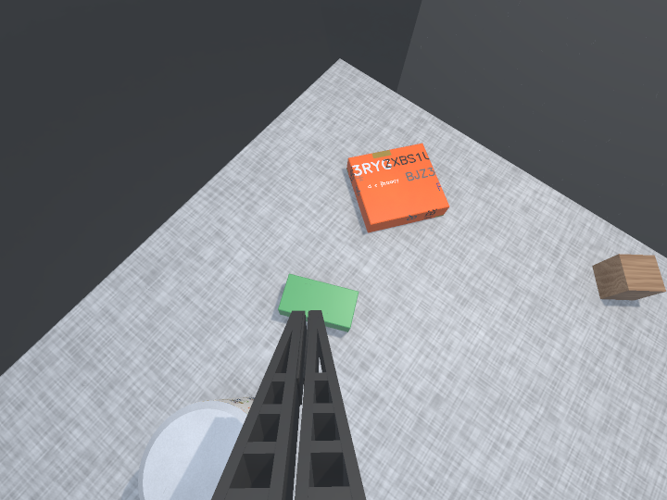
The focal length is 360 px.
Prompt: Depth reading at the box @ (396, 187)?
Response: About 36.9 centimetres

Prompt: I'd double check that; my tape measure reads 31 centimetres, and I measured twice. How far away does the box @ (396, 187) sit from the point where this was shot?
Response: 31 centimetres

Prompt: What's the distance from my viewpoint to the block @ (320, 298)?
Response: About 27 centimetres

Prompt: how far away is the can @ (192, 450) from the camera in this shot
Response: About 15.9 centimetres

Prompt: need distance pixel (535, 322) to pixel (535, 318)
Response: About 0.3 centimetres

